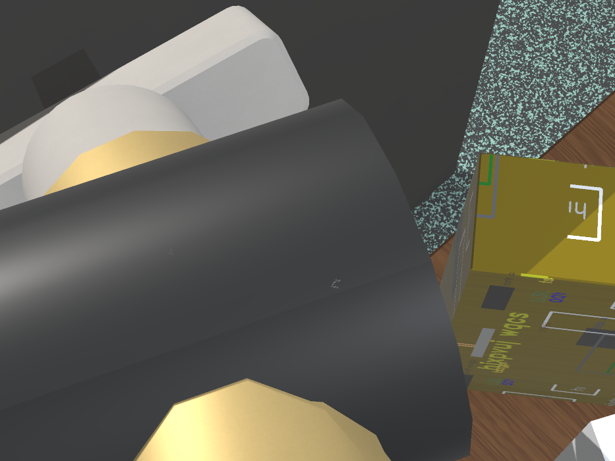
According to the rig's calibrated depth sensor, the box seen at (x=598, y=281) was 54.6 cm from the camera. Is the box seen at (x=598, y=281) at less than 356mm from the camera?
nope

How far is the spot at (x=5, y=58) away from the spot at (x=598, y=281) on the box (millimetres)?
approx. 324mm

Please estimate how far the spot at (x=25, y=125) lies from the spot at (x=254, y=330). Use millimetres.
approx. 215mm

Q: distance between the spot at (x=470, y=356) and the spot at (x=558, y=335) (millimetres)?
approx. 64mm

